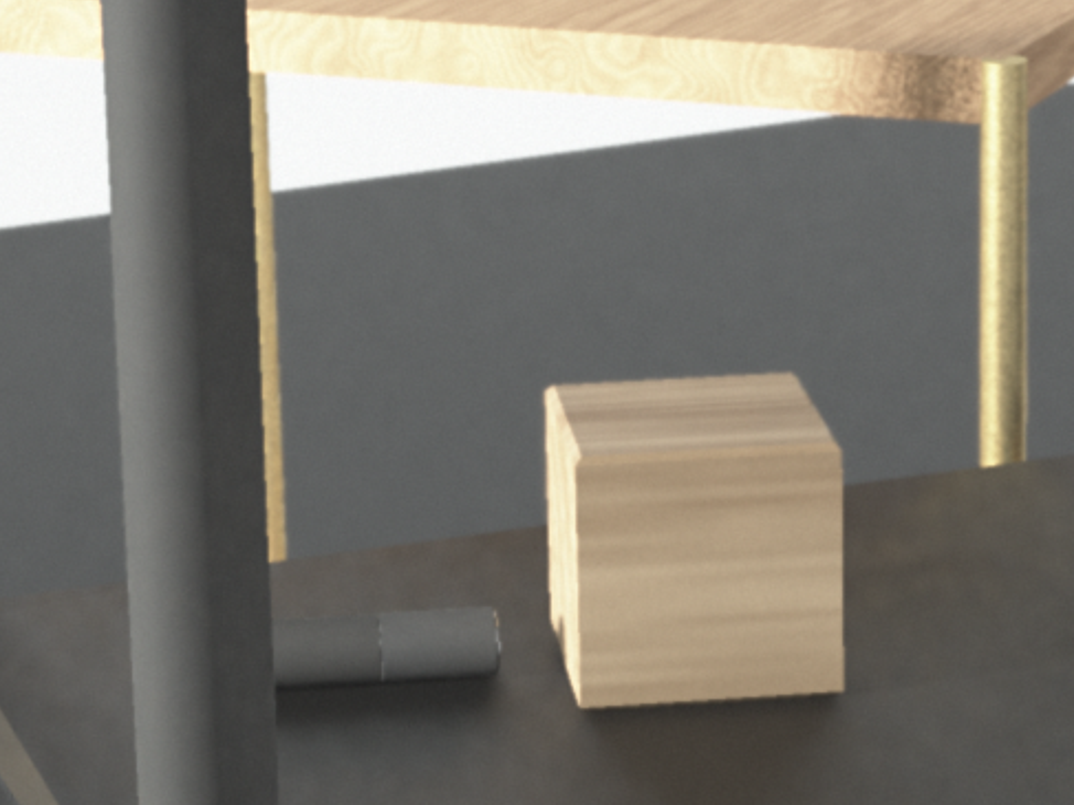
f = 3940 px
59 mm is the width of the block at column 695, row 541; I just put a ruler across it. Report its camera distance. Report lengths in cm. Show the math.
Actual size: about 5.9 cm (from the question)
Edges: (550, 549), (841, 534)
Size in pixels = sqrt((841 - 550)^2 + (549 - 534)^2) = 291 px
Depth = focal length * actual size / size in pixels = 3940 * 5.9 / 291 = 79.9 cm
